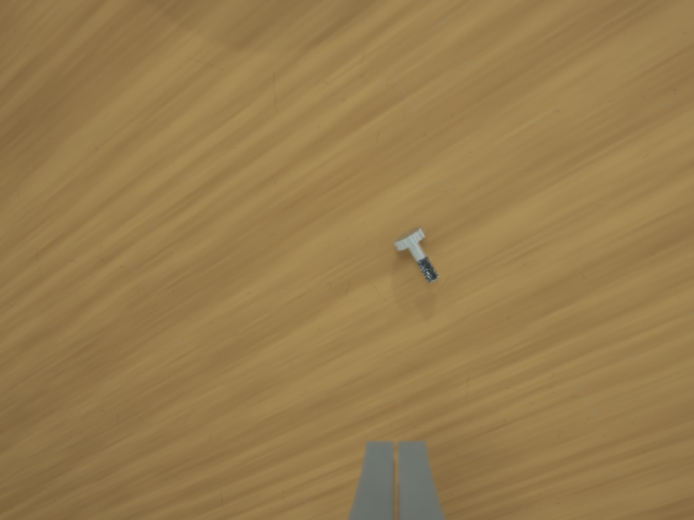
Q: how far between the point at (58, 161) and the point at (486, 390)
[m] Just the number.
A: 0.238
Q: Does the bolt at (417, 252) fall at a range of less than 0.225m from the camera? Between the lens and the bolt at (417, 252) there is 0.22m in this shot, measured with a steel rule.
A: yes
